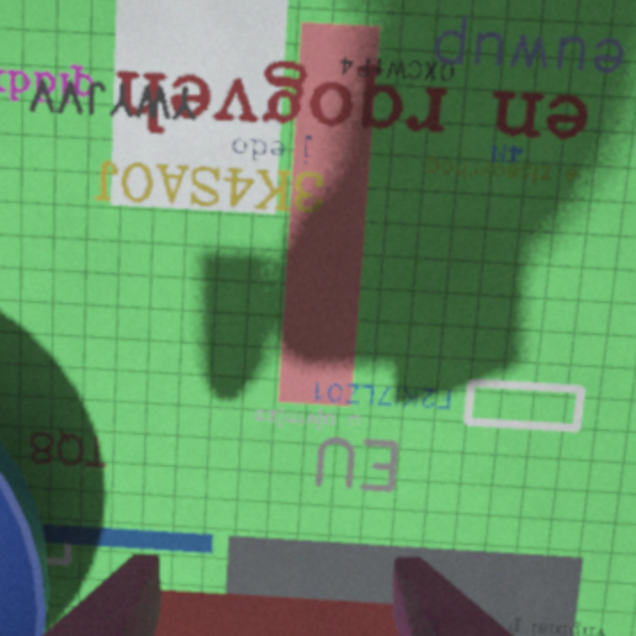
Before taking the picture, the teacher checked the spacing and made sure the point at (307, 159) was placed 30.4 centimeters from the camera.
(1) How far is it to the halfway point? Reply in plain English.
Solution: Going by the figure you gave, it's 15.2 centimeters.
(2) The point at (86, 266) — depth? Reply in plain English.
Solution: In camera coordinates, the point at (86, 266) has a depth of 30.1 centimeters.
